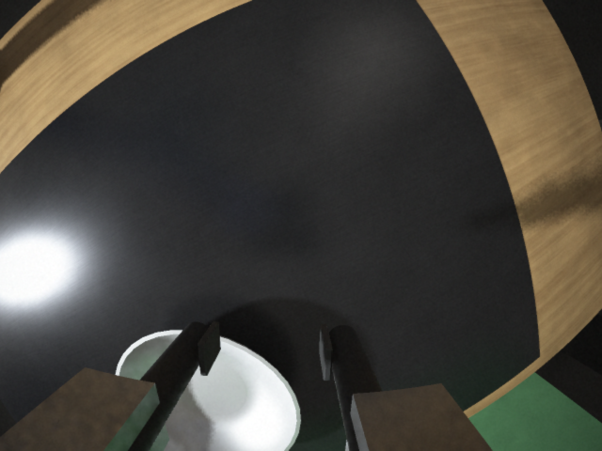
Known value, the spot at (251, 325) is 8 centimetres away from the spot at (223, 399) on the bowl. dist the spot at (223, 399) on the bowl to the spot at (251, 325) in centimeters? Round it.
8 centimetres.
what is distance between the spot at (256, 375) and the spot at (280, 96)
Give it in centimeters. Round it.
About 22 centimetres.
